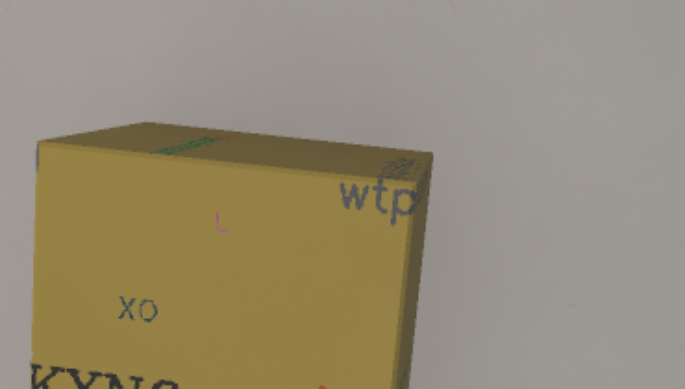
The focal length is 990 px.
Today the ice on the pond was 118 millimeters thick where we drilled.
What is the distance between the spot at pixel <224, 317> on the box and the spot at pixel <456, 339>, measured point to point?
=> 77 millimeters
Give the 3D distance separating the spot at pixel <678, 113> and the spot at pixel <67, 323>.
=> 141 millimeters
